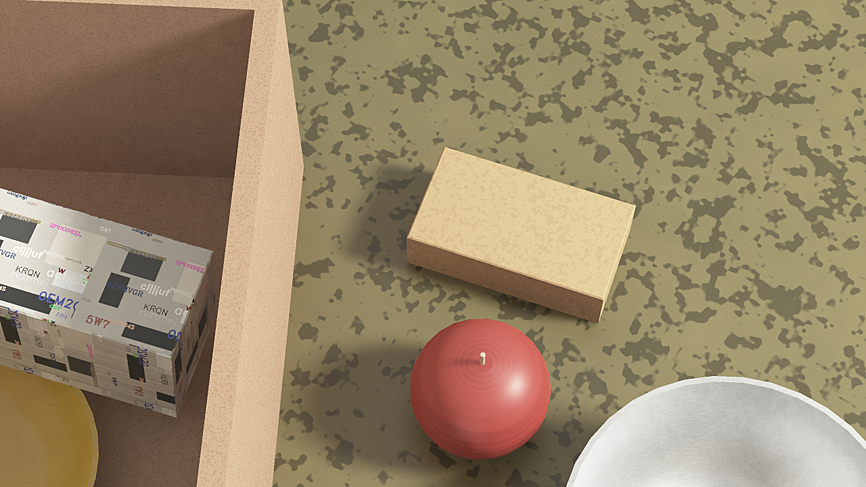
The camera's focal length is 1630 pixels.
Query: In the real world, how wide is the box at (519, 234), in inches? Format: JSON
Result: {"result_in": 2.7}
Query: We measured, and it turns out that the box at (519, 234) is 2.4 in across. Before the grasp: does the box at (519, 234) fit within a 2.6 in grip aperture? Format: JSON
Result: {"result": true}
